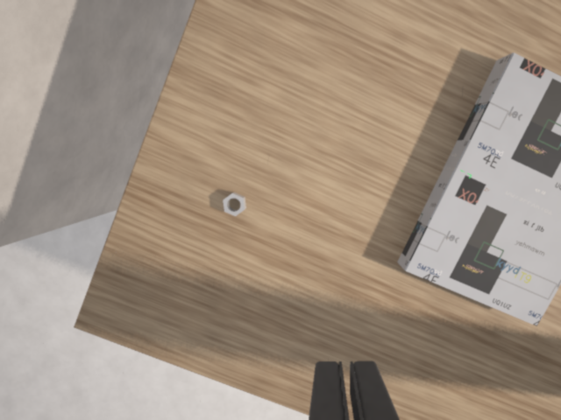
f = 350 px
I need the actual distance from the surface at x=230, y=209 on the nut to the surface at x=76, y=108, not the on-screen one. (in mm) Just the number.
315
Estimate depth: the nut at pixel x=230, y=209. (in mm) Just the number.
341
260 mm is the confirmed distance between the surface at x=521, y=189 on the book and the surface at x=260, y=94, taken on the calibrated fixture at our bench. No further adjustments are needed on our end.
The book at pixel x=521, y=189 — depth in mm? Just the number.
307
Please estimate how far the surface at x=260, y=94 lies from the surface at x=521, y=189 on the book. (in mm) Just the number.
260
